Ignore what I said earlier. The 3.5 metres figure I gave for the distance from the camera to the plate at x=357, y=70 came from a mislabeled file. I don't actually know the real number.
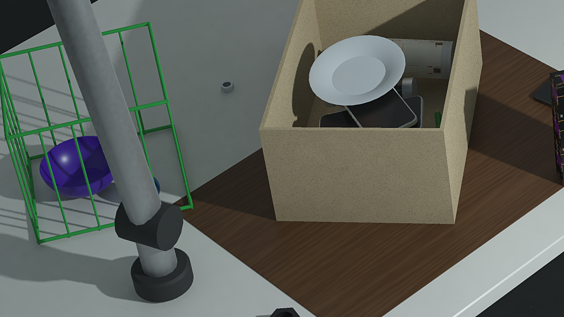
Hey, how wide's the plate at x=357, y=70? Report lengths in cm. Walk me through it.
Depth: about 267.8 cm
Edges: (310, 83), (404, 56)
Apparent size = sqrt((404 - 310)^2 + (83 - 56)^2) = 98 px
Focal length: about 1820 px
Actual size = depth * apparent size / focal length = 267.8 * 98 / 1820 = 14.4 cm
